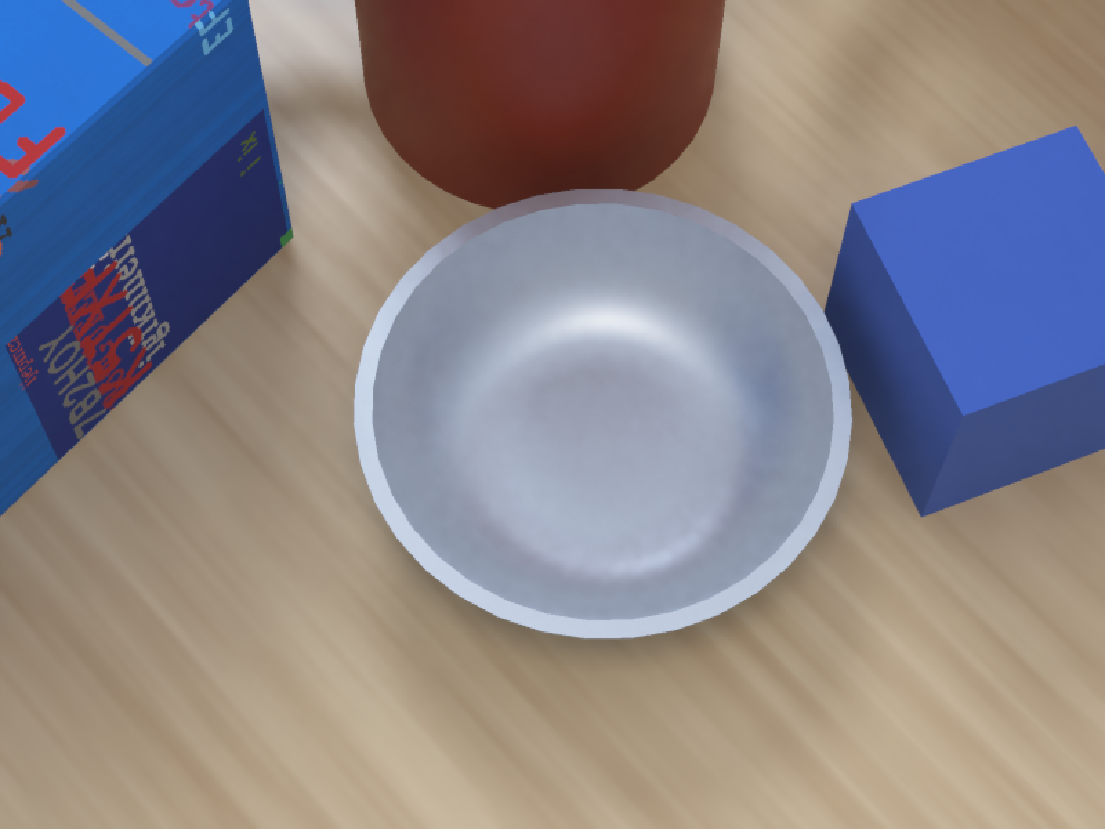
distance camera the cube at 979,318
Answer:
Roughly 35.2 cm.
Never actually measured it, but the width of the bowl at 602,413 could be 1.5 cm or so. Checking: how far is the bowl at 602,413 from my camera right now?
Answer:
Roughly 38.6 cm.
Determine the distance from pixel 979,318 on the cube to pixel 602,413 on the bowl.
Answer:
Roughly 6.9 cm.
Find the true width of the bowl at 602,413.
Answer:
Roughly 8.1 cm.
